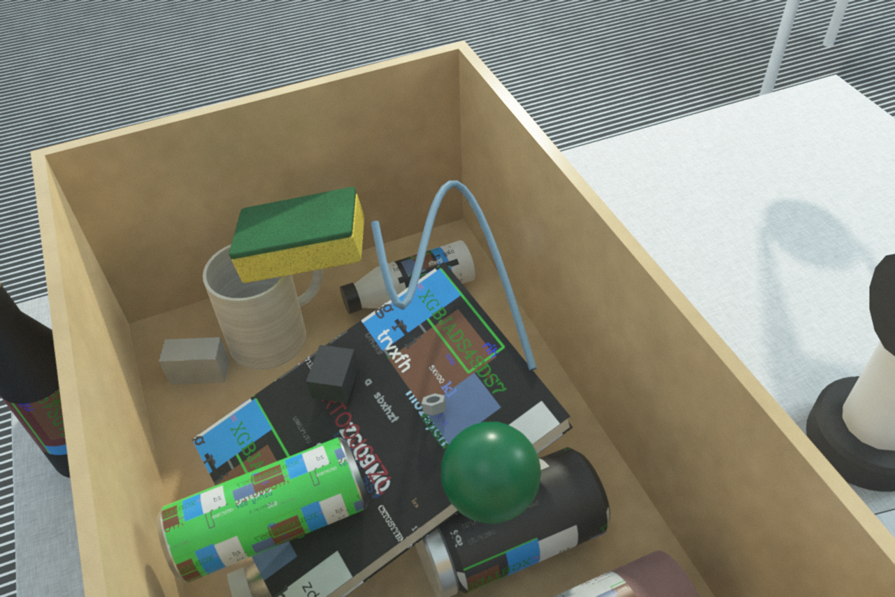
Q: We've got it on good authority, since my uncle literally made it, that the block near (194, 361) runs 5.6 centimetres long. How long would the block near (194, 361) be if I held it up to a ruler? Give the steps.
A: Real span = 5.6 cm (given)
Answer: 5.6 cm
